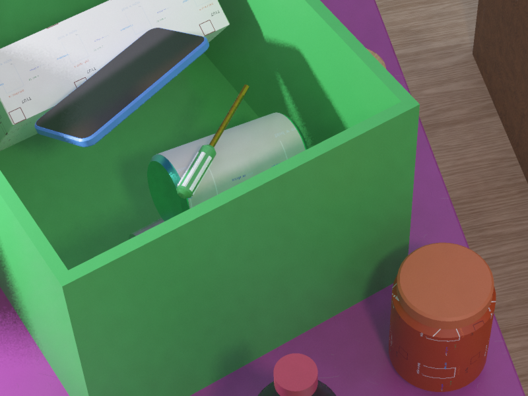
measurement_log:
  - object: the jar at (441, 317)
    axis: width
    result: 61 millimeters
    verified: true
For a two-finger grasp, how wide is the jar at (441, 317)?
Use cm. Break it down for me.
Actual size = 6.1 cm (from the question)
There's nothing to calculate: the width is 6.1 cm.
